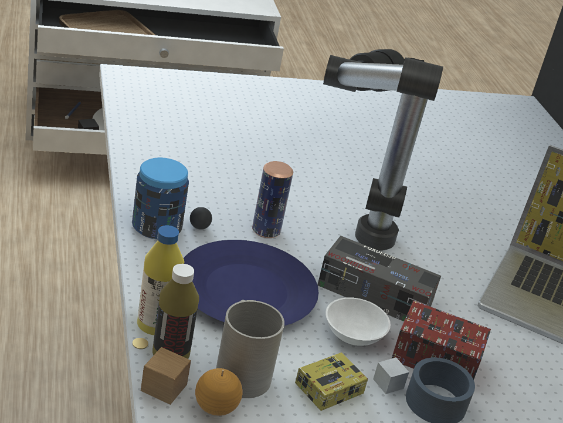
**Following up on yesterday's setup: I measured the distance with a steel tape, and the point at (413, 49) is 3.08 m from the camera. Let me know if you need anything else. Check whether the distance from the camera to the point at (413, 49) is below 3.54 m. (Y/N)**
Y.

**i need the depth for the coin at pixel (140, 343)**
~1.05 m.

